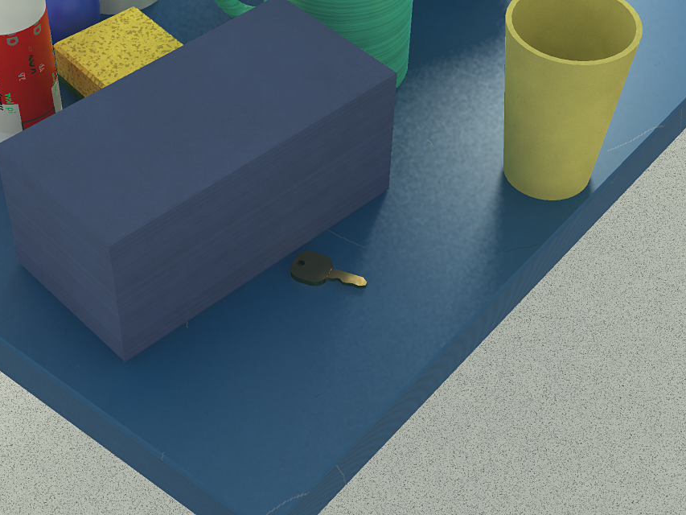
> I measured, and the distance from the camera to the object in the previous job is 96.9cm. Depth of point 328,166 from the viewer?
about 68.6cm
